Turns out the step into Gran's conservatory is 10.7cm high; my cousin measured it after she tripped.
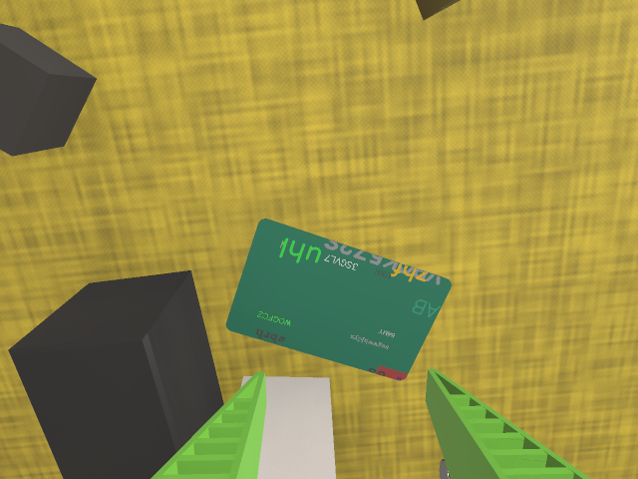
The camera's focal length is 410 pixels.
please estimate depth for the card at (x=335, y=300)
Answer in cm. 17.8
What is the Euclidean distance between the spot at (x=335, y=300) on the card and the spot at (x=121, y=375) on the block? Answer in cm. 8.6
